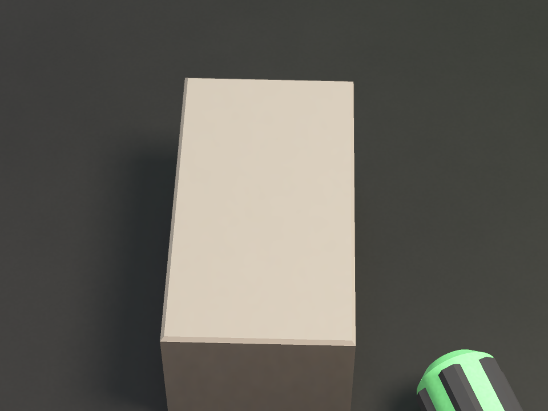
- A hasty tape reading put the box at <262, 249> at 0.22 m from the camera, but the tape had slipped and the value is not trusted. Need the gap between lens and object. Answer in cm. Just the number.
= 30.5
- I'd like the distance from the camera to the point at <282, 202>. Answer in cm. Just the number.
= 31.3
